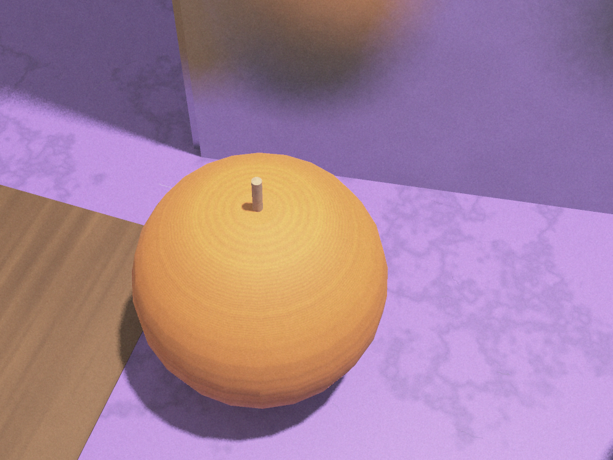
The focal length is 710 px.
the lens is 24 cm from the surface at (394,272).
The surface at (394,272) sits 24 cm from the camera.
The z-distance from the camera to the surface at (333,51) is 21.7 cm.
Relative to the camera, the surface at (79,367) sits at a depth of 21.6 cm.
